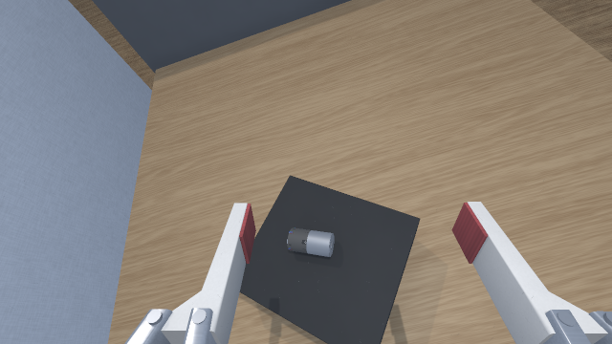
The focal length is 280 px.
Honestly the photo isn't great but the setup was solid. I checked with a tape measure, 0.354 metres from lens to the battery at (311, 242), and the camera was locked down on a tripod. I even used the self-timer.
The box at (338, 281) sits 0.351 metres from the camera.
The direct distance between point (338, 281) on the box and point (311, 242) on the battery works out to 0.06 metres.
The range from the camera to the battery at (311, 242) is 0.354 metres.
